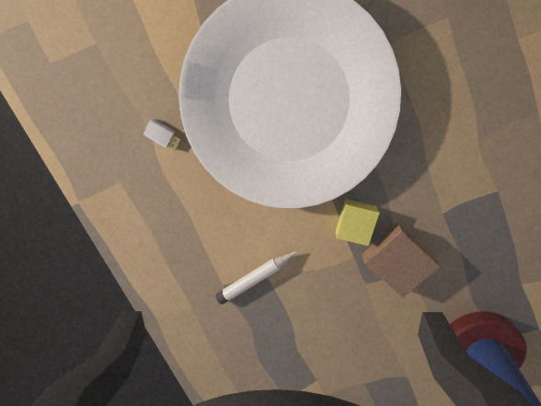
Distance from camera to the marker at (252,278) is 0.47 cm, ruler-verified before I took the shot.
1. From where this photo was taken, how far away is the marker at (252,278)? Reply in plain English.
0.47 cm can't be right. It looks like about 0.472 m.
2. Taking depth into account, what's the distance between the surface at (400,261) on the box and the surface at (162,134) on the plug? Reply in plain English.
It comes to 0.283 m.
